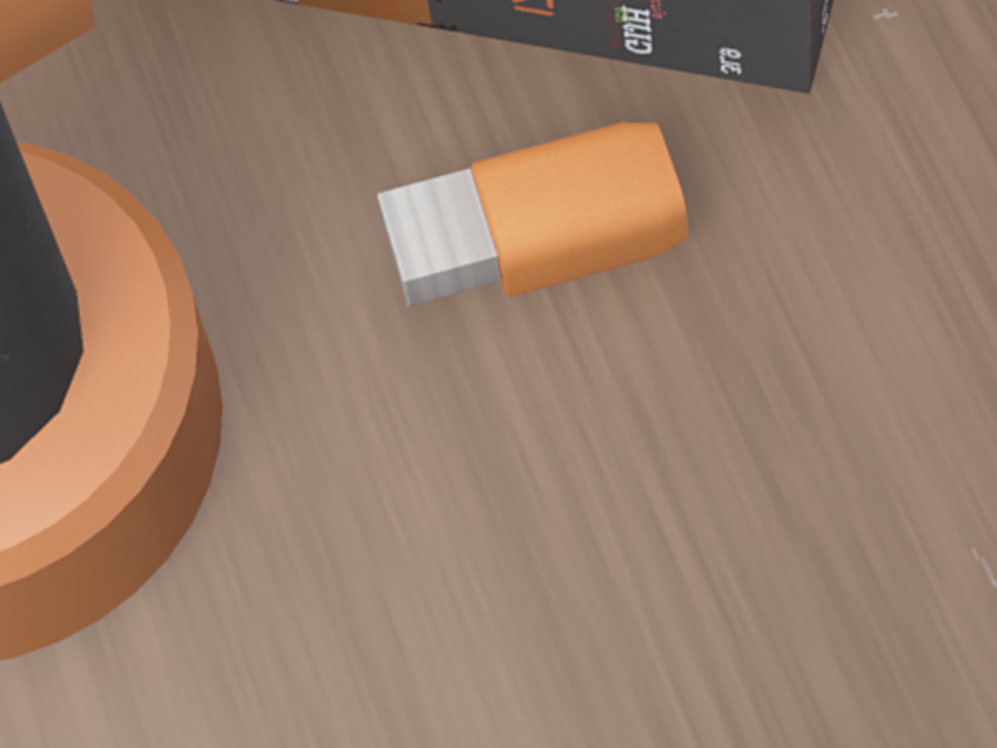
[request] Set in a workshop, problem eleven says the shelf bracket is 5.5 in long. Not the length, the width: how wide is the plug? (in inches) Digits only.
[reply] 1
